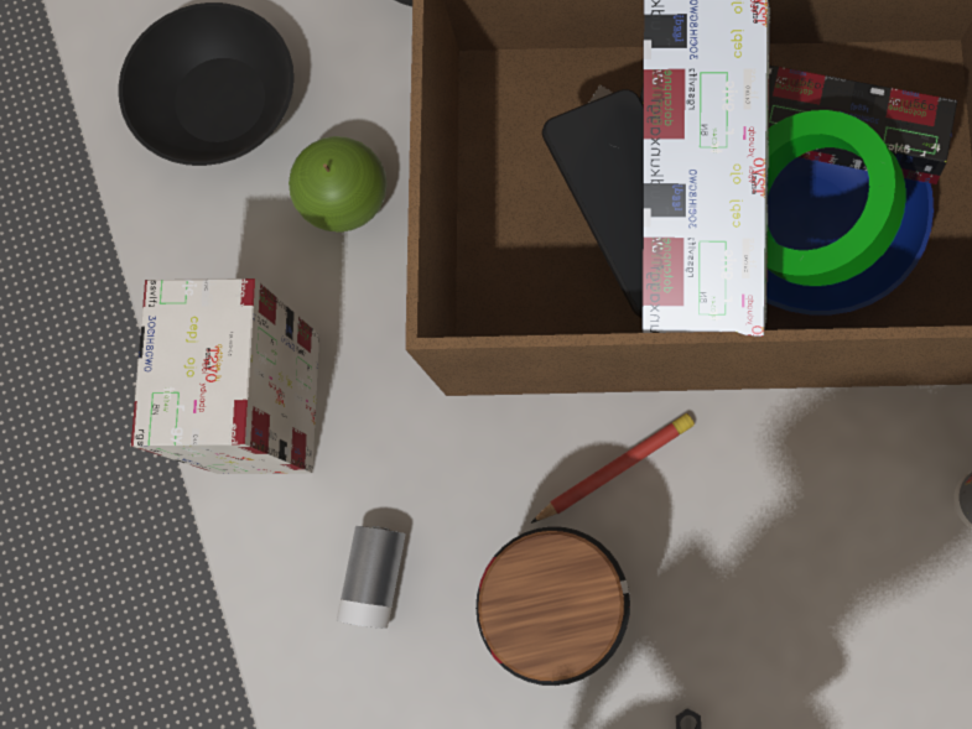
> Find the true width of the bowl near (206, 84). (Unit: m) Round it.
Roughly 0.12 meters.
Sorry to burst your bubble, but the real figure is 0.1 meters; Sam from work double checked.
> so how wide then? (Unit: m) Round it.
0.1 meters.
